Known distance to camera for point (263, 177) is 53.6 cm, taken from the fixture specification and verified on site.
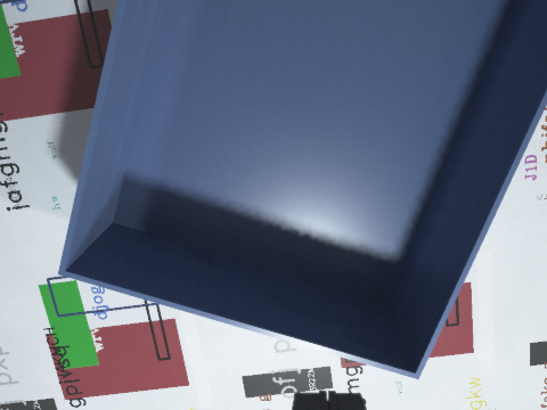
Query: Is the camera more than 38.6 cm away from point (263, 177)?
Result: yes
